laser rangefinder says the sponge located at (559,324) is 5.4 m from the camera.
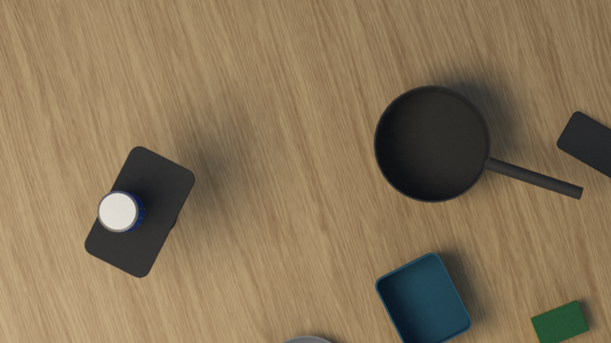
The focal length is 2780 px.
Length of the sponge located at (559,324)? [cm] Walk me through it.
Distance from the camera = 540.0 cm (from the question)
Opposite edges: (535, 333), (583, 314)
Size in pixels = √((583 - 535)² + (333 - 314)²) = 52 px
Actual size = distance from the camera × size in pixels / focal length = 540.0 × 52 / 2780 = 10.1 cm
